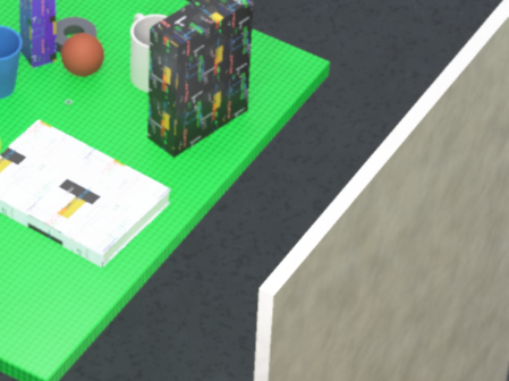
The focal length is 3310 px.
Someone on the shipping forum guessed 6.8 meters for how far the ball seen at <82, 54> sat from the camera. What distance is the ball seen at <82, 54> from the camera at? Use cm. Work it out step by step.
Real size ≈ 6.4 cm
Opposite edges: (61, 54), (103, 54)
Apparent size = 103 - 61 = 42 px
Distance = focal length * real size / apparent size = 3310 * 6.4 / 42 = 504.4 cm
